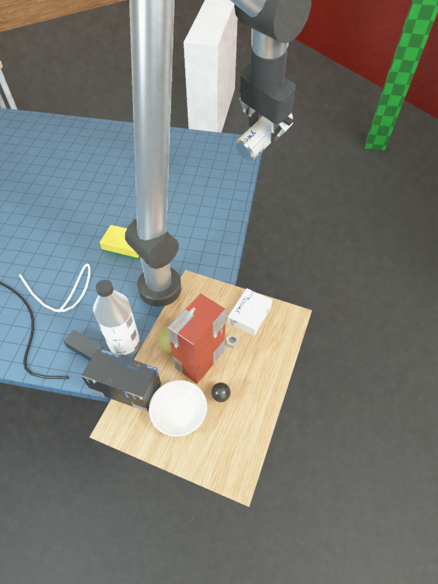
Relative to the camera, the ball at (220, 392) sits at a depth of 831 mm.
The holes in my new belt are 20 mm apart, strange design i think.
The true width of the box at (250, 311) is 72 mm.
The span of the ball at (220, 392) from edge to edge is 38 mm.
